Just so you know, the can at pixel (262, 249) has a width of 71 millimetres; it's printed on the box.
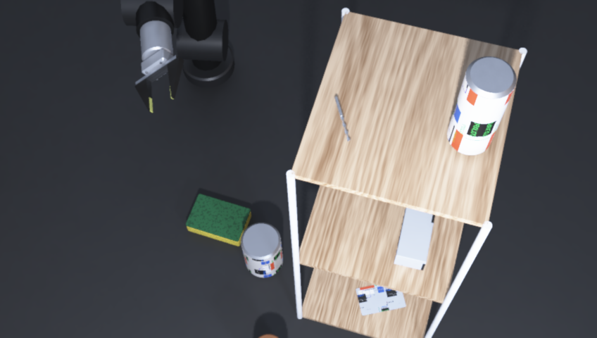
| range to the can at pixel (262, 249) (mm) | 1386 |
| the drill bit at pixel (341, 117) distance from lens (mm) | 923 |
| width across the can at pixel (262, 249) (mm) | 71 |
